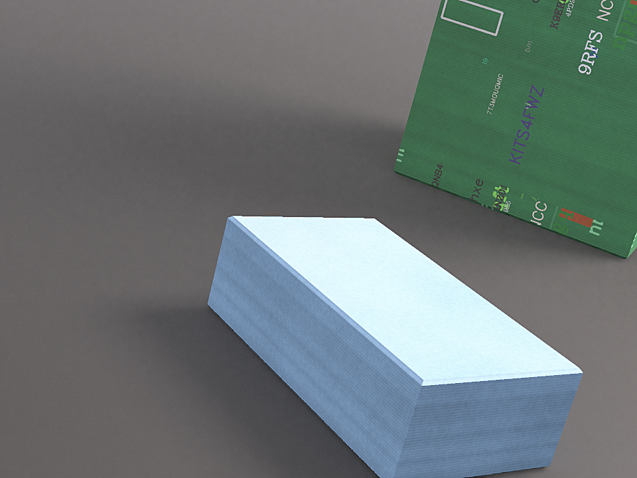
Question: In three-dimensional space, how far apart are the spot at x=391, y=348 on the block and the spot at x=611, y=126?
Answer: approx. 0.15 m

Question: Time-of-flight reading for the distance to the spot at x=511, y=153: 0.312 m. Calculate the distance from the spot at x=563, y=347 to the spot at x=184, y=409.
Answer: approx. 0.09 m

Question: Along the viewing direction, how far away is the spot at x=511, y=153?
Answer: 0.312 m

